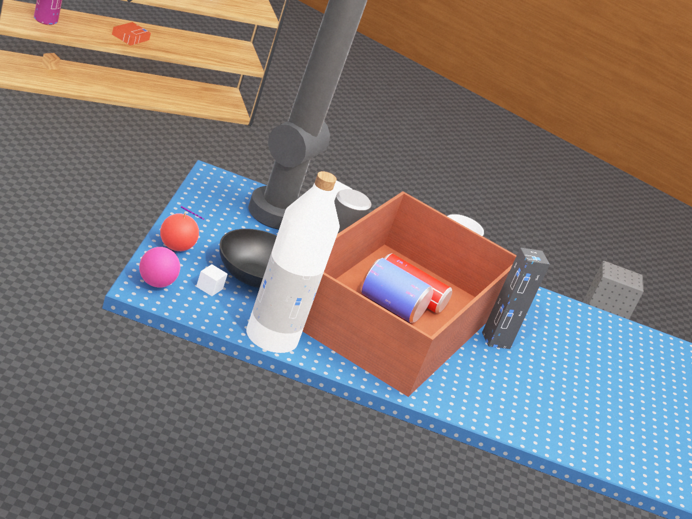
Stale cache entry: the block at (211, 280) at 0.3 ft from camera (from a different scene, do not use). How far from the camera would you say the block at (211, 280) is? The camera is separated from the block at (211, 280) by 7 ft.
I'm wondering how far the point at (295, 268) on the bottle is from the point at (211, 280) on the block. The Euclidean distance from the point at (211, 280) on the block to the point at (295, 268) on the bottle measures 0.7 ft.
